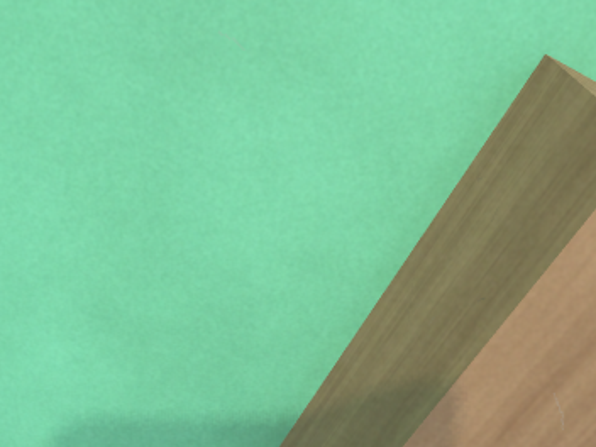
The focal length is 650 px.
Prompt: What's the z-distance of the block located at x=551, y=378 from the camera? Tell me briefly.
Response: I'd say 3 inches.

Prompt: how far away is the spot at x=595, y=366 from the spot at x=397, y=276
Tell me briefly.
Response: 1.6 inches or so.

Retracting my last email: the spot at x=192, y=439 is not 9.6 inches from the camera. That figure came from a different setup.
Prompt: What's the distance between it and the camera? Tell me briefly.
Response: Its depth is about 5.2 inches.

